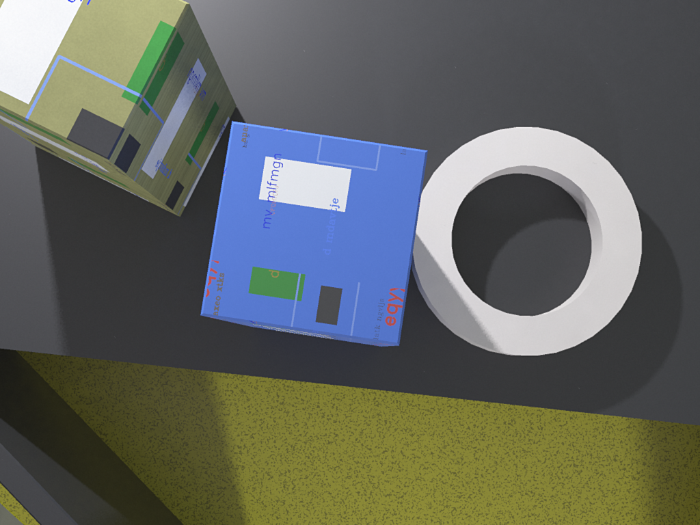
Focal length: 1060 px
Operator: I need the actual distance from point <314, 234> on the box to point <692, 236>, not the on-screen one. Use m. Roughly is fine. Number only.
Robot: 0.27
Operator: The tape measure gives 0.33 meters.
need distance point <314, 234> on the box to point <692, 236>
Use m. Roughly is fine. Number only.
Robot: 0.33
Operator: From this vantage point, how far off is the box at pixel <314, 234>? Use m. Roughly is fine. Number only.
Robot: 0.43
